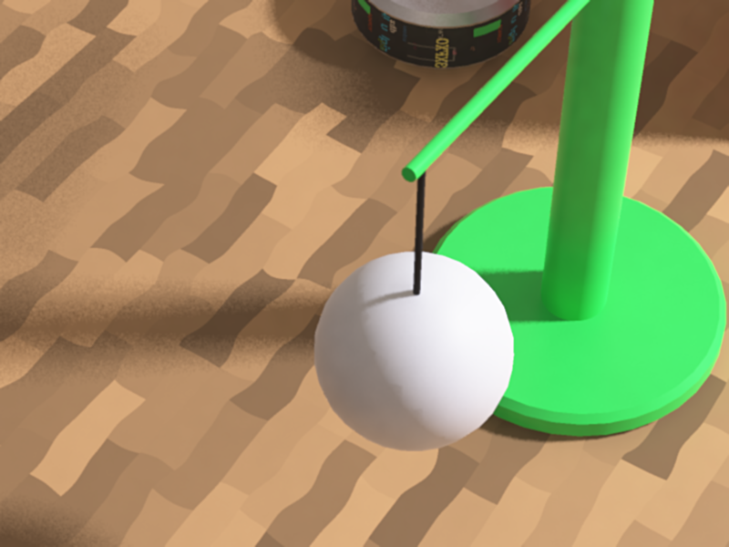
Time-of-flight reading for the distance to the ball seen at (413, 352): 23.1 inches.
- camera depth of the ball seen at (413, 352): 23.1 inches
